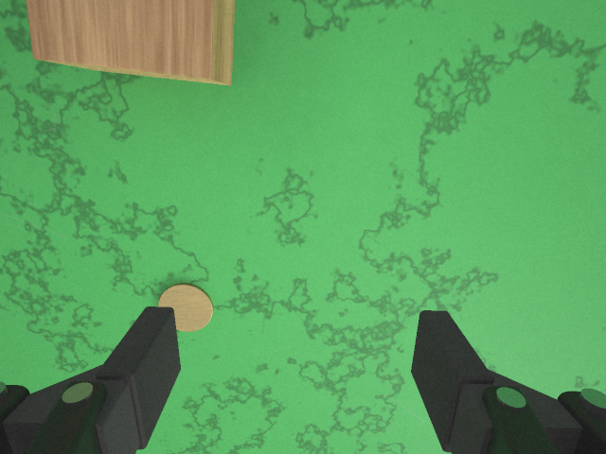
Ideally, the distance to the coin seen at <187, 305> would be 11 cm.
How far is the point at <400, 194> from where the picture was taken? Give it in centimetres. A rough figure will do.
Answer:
I'd estimate 14 cm.
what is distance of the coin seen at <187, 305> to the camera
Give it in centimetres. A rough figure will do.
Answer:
I'd estimate 15 cm.
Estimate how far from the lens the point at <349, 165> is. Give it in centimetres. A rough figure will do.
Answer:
It's 13 cm away.
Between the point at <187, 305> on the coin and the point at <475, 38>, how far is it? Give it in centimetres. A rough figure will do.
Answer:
Close to 15 cm.
